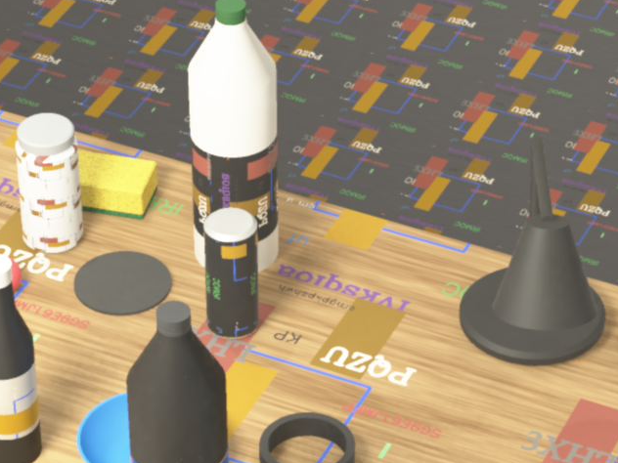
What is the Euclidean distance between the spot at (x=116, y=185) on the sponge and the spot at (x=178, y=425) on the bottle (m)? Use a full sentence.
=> A string stretched from the spot at (x=116, y=185) on the sponge to the spot at (x=178, y=425) on the bottle would measure 0.61 meters.
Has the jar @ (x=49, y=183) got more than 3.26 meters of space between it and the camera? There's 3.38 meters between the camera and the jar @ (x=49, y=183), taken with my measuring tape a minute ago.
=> yes
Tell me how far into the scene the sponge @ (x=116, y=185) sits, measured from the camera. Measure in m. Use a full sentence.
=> Along the camera's viewing axis, the sponge @ (x=116, y=185) is 3.48 meters out.
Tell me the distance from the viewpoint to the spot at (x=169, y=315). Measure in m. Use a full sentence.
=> The spot at (x=169, y=315) has a depth from the camera of 2.83 meters.
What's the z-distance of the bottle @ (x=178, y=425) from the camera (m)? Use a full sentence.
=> Measured from the camera, the bottle @ (x=178, y=425) is 2.86 meters away.
